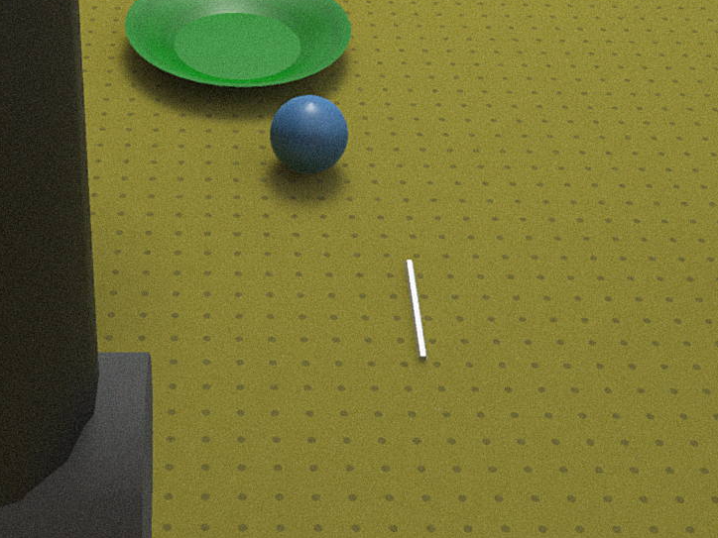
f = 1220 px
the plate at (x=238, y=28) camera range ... 94.6 cm
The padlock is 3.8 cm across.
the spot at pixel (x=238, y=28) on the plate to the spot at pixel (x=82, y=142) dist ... 64.9 cm
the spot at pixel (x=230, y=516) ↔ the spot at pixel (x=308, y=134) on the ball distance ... 27.6 cm
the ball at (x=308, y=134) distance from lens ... 78.3 cm
